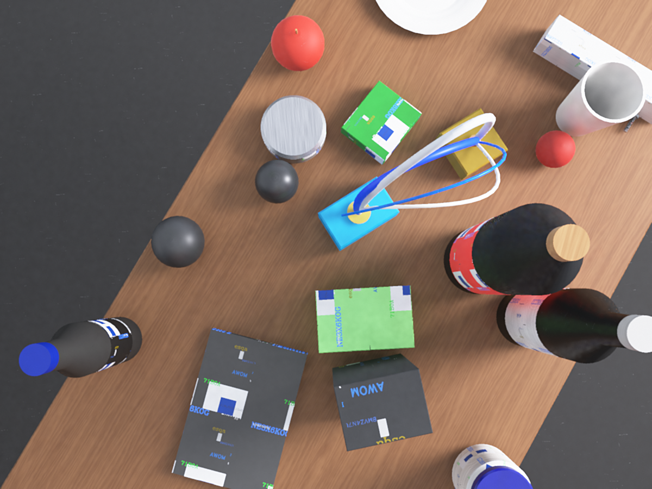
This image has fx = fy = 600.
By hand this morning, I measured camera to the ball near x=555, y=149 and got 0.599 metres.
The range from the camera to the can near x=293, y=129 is 0.61 metres.
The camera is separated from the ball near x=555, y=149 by 0.599 metres.
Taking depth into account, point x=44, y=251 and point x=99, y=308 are 0.161 metres apart.
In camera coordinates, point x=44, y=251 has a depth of 1.208 metres.
